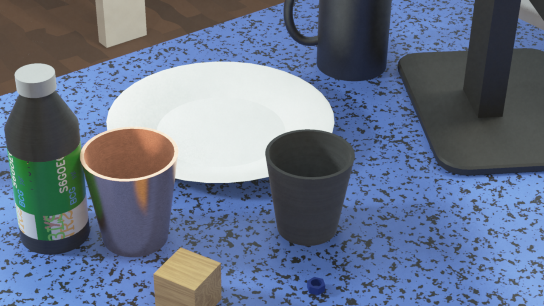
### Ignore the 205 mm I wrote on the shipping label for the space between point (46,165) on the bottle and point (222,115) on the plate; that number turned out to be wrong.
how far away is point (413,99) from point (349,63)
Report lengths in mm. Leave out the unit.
81

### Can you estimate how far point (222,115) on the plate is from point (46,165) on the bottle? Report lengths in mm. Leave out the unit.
259

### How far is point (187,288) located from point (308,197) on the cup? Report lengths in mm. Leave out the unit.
128

